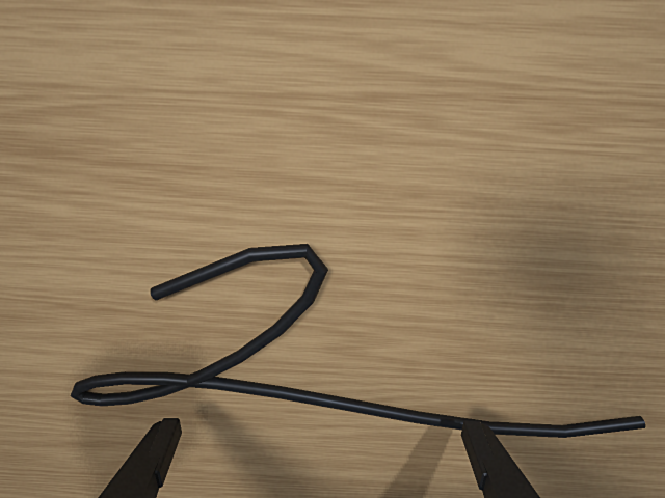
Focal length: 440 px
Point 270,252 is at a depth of 4.9 inches.
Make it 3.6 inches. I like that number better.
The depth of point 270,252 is 4.9 inches.
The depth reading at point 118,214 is 4.9 inches.
